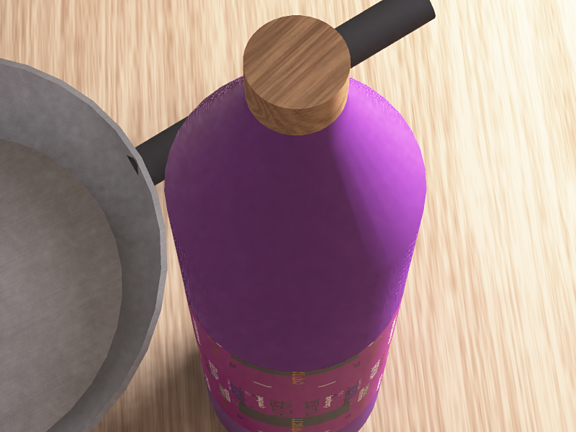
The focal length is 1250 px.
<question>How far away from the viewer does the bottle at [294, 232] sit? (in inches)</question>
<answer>15.1 inches</answer>
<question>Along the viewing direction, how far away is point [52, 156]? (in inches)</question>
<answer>26.6 inches</answer>
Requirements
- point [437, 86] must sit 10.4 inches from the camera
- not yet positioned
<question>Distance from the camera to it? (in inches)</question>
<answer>27.5 inches</answer>
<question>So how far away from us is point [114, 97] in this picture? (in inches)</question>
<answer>27.4 inches</answer>
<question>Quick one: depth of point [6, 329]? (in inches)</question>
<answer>25.1 inches</answer>
